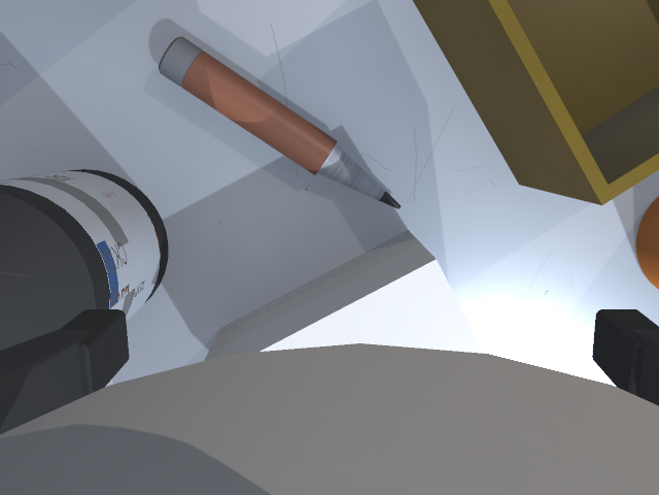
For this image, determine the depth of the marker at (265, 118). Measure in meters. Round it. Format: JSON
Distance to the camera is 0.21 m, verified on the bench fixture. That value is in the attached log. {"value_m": 0.21}
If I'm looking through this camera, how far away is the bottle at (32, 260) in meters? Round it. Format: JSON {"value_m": 0.14}
